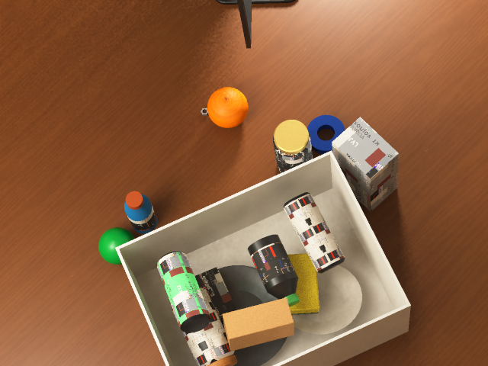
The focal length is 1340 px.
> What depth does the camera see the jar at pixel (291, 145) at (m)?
About 2.33 m
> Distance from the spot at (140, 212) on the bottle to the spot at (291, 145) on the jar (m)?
About 0.29 m
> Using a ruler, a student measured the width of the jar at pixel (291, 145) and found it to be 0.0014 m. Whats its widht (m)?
I think there's been a mix-up: it looks like 0.07 m, not 0.0014 m.
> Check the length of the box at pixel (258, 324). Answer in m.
About 0.11 m
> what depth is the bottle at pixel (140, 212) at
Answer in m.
About 2.35 m
